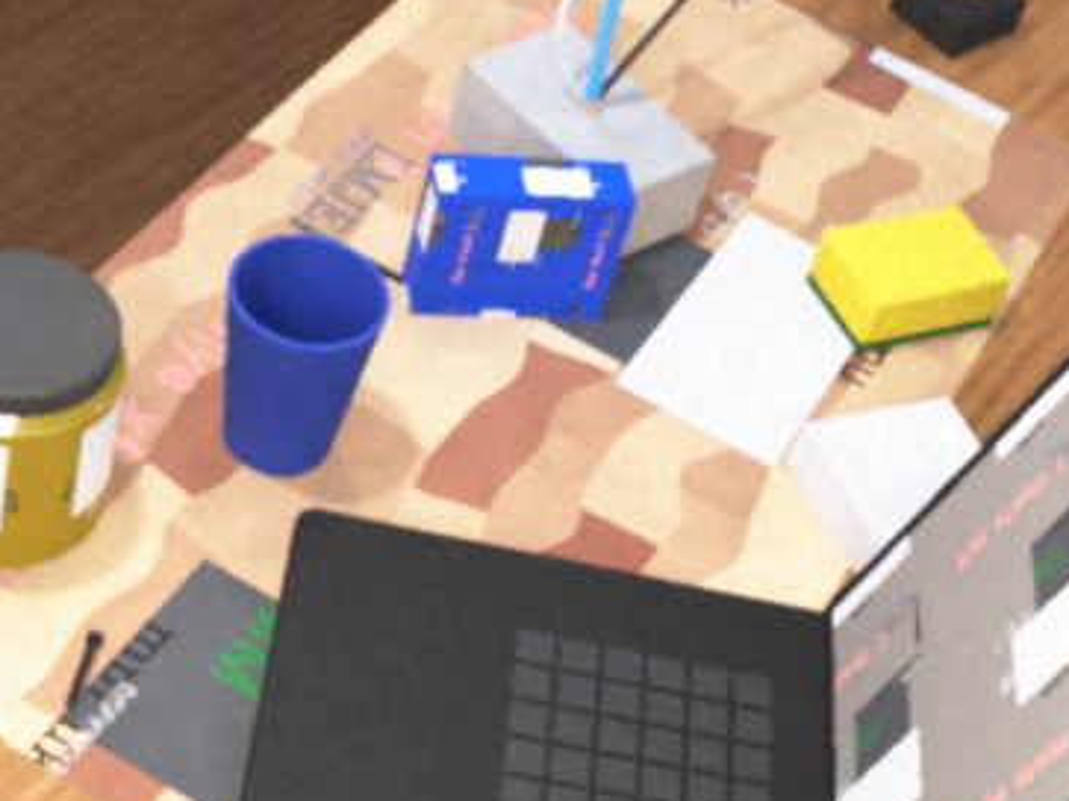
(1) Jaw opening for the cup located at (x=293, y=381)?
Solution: 2.4 in
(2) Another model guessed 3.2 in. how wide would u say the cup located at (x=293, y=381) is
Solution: 2.4 in
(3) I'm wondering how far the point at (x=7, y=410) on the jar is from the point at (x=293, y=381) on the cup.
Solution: 5.2 in
